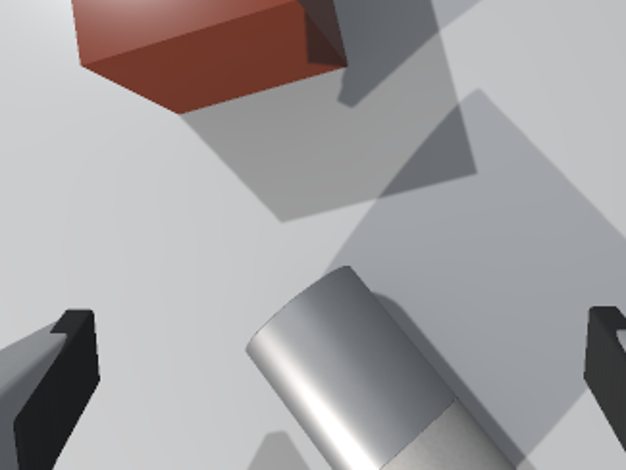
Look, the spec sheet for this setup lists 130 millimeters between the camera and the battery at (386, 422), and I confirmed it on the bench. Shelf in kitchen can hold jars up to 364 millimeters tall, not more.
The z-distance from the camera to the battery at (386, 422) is 130 millimeters.
